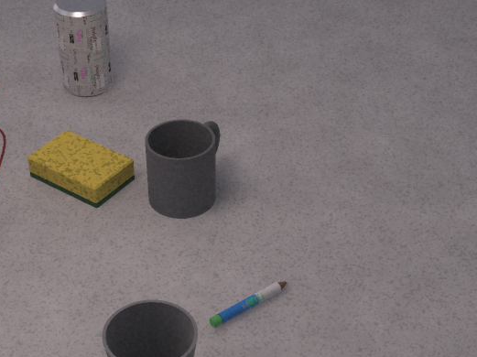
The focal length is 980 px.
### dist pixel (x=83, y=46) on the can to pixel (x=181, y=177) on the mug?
276 mm

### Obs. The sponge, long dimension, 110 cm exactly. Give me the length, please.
About 109 mm, going by the photo. Is 110 cm a typo?

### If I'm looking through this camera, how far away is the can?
1218 mm

